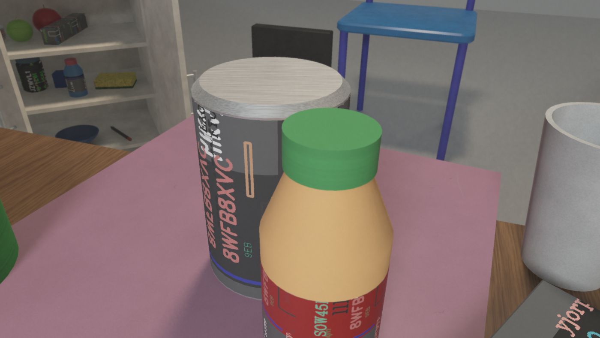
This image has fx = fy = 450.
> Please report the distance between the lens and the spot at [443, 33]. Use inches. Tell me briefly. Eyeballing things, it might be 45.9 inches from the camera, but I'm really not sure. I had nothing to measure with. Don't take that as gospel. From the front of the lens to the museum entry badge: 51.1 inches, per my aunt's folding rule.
Somewhere near 53.8 inches.
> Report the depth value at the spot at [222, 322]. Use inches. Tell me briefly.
Looks like 8.7 inches.
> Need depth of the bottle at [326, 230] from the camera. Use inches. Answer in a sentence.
I'd say 5.2 inches.
